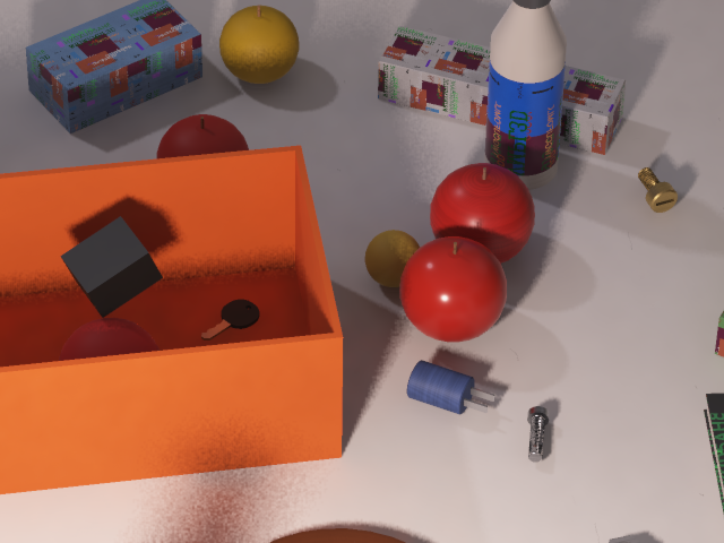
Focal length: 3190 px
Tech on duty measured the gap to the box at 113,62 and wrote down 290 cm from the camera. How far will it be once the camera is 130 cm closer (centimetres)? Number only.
160

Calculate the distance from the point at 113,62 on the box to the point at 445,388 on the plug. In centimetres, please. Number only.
48

